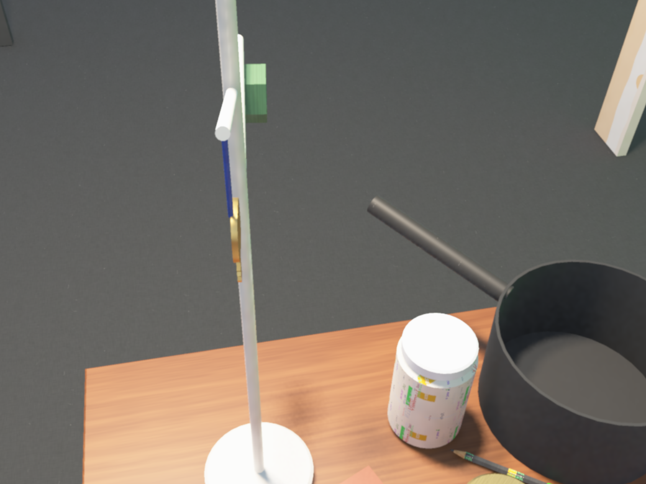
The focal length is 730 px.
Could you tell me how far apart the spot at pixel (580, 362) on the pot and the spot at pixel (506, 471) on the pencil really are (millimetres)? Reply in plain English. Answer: A straight line from the spot at pixel (580, 362) on the pot to the spot at pixel (506, 471) on the pencil would be 173 millimetres long.
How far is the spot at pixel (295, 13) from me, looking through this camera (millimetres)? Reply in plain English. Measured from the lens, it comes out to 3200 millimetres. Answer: Seen from the camera, the spot at pixel (295, 13) lies at a depth of 3200 millimetres.
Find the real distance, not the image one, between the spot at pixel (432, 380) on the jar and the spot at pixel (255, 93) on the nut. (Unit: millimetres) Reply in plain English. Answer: The distance from the spot at pixel (432, 380) on the jar to the spot at pixel (255, 93) on the nut is 329 millimetres.
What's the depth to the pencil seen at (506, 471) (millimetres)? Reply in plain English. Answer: The pencil seen at (506, 471) has a depth from the camera of 772 millimetres.
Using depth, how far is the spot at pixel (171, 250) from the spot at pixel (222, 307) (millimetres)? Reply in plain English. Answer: A string stretched from the spot at pixel (171, 250) to the spot at pixel (222, 307) would measure 274 millimetres.
